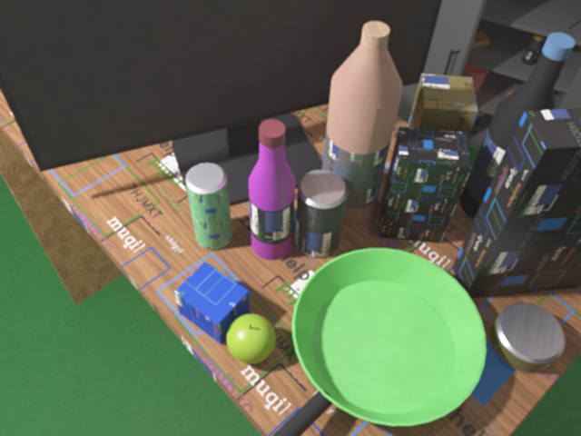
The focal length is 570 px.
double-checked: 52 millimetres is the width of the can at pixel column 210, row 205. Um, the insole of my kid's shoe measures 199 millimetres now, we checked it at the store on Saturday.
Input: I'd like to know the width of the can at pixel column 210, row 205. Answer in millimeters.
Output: 52 millimetres.
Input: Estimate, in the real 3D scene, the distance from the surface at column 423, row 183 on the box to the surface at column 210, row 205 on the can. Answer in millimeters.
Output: Around 282 millimetres.
